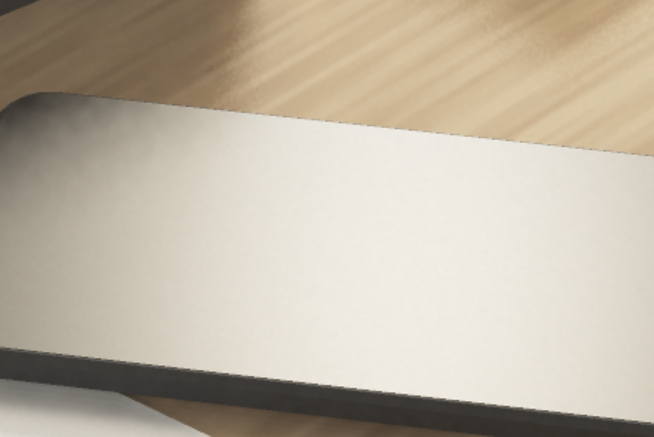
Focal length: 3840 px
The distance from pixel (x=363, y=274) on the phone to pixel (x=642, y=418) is 65 mm.
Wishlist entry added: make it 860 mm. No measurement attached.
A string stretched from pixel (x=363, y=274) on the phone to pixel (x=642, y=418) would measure 65 mm.
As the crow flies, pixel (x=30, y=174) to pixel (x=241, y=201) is 43 mm.
